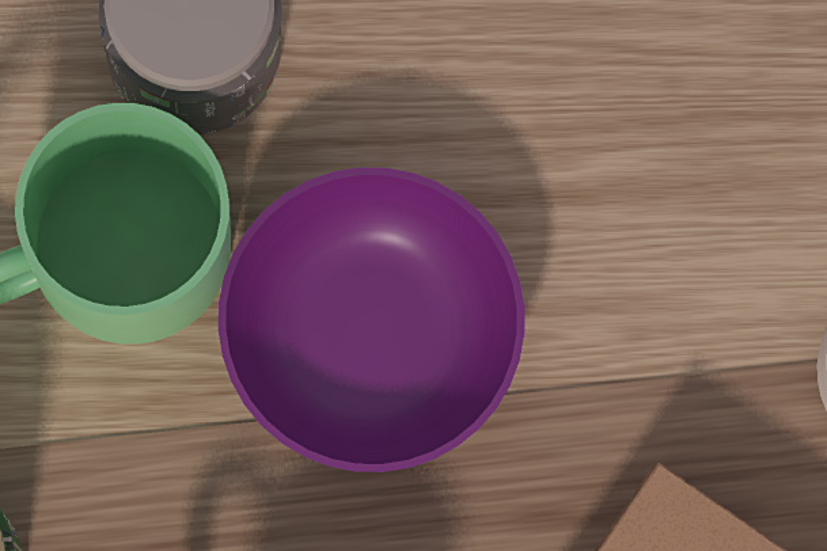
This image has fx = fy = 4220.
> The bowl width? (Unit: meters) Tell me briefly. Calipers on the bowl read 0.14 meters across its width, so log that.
You said it's 0.14 meters.
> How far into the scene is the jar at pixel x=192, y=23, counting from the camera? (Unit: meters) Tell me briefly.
The depth is 1.87 meters.
